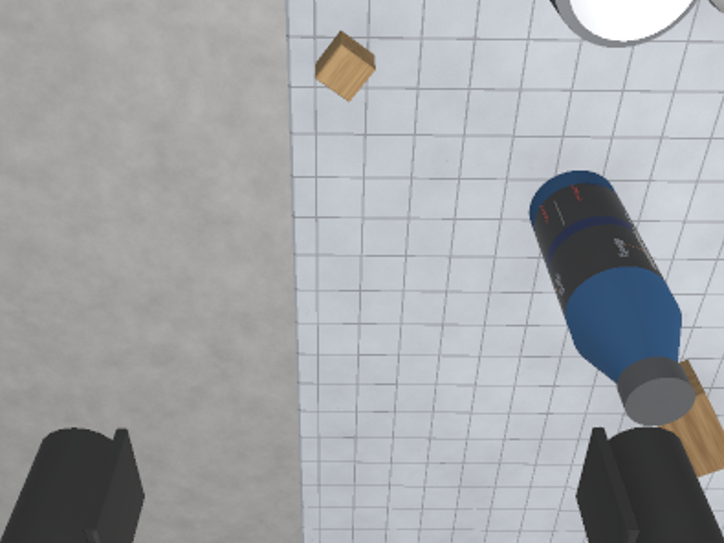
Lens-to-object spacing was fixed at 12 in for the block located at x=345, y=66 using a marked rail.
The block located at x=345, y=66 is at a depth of 12 in.
